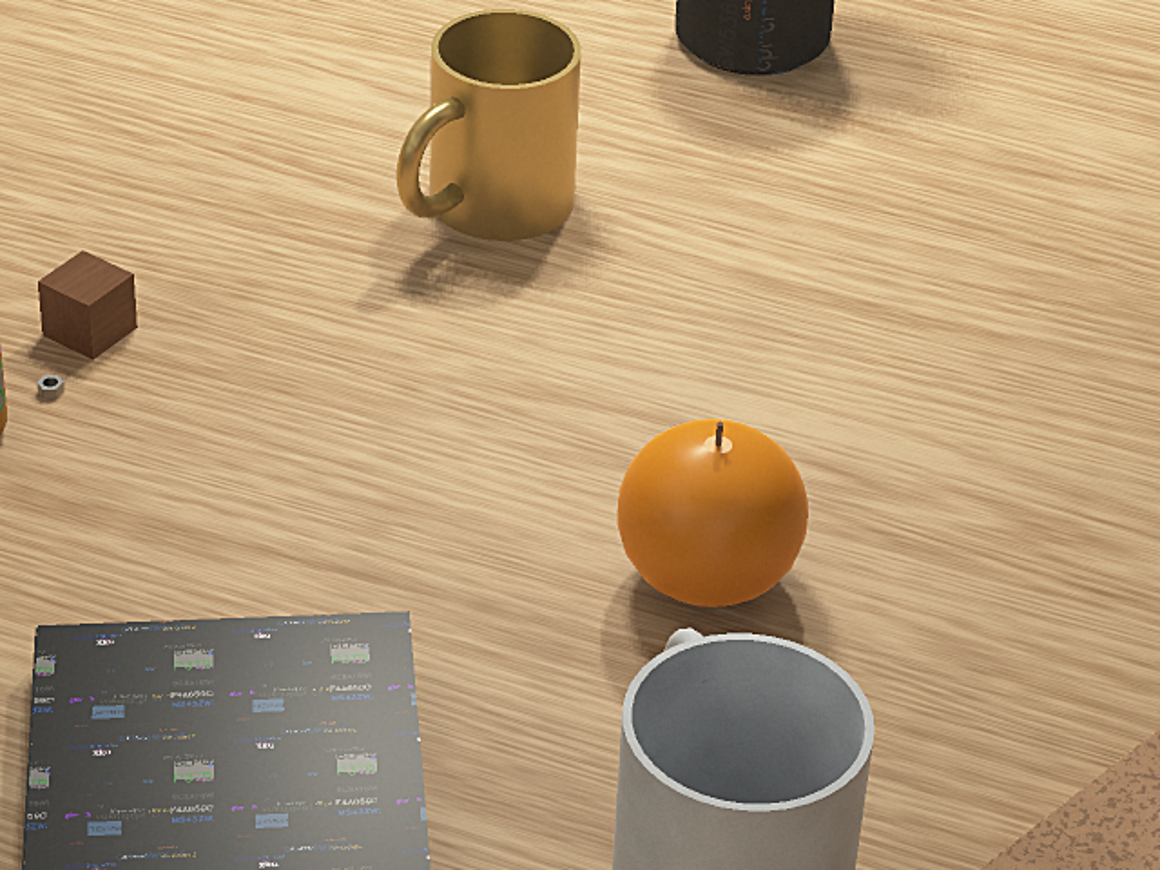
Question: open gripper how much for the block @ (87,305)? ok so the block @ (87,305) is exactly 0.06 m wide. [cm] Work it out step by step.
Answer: Real size ≈ 6.0 cm (your figure)
No estimate is needed, so the answer is 6.0 cm.
